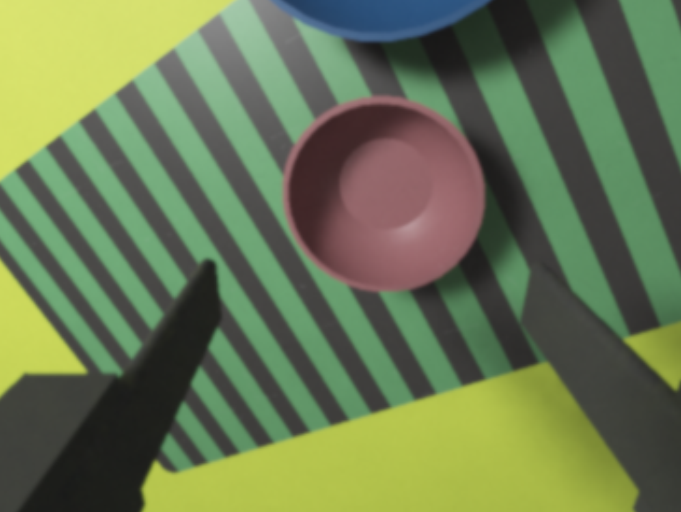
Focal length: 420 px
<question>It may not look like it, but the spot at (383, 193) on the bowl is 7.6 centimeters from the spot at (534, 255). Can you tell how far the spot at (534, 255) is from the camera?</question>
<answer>19.7 centimeters</answer>
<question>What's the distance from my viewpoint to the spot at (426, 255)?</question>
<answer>18.9 centimeters</answer>
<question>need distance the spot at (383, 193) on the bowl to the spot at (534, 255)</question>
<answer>7.6 centimeters</answer>
